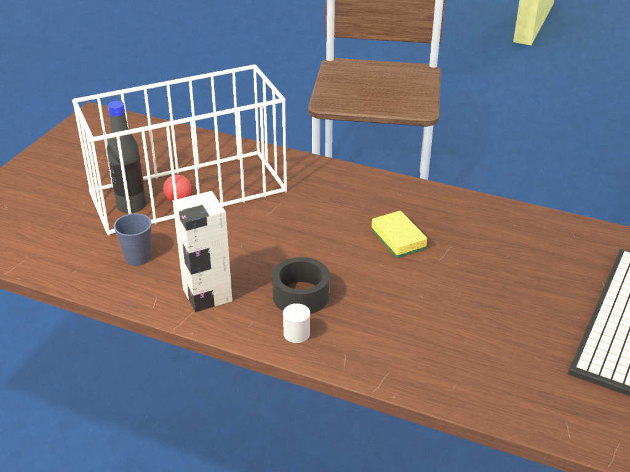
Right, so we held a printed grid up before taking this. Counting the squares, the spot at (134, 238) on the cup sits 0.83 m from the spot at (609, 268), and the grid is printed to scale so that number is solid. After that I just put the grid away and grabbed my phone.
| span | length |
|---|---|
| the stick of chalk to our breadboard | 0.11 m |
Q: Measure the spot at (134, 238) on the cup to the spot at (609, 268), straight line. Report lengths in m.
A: 0.83 m
